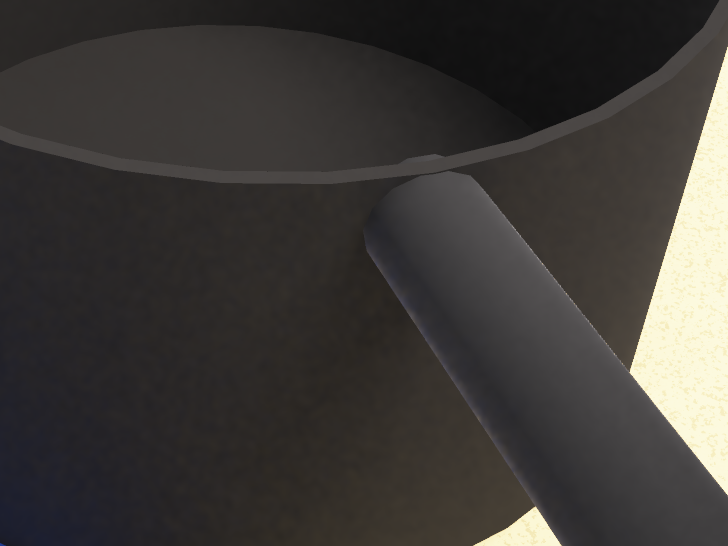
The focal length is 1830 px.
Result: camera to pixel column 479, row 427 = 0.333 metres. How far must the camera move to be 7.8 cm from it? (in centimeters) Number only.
25.5
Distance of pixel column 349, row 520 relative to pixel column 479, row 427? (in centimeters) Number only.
3
